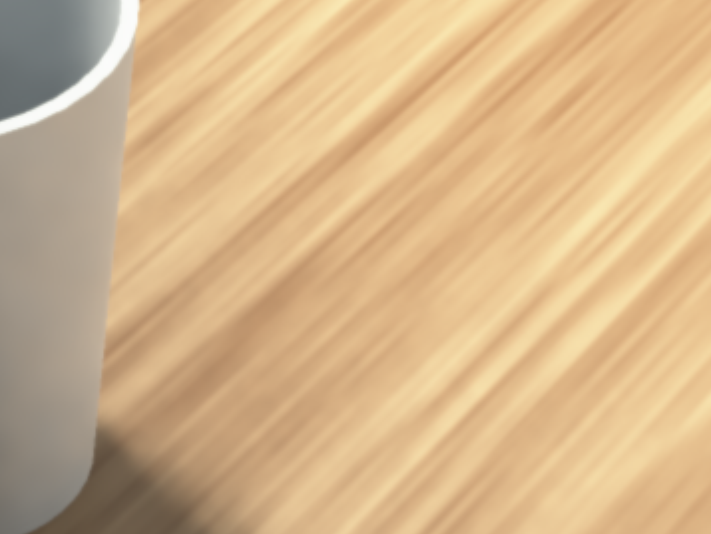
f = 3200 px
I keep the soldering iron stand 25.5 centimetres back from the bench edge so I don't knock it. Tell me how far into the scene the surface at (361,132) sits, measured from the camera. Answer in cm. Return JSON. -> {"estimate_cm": 72.9}
